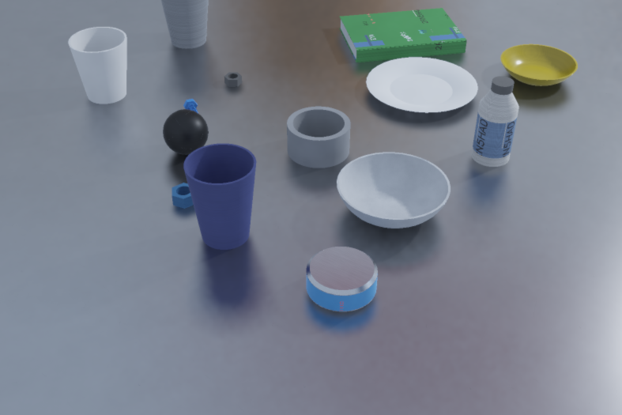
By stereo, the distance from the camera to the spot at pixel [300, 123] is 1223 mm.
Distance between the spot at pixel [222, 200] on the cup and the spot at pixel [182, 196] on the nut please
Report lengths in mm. Approx. 140 mm.
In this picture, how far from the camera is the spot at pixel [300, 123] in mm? 1223 mm.
